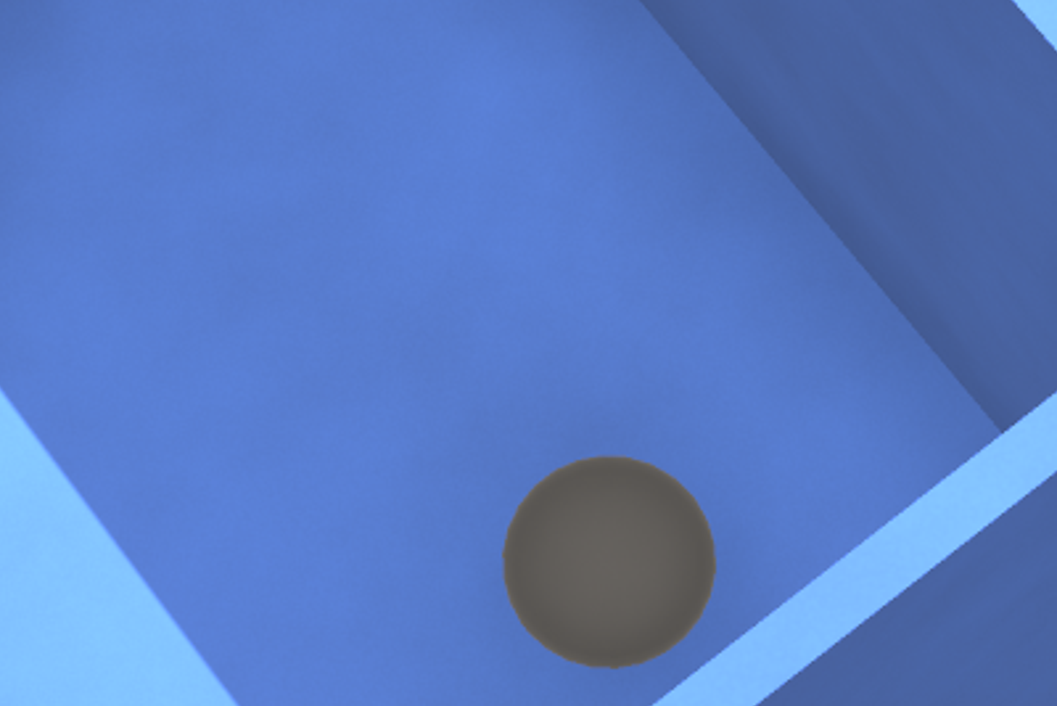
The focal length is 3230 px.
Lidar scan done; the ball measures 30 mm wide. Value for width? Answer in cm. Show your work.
Physical size ≈ 3.0 cm (your figure)
There's nothing to calculate: the width is 3.0 cm.
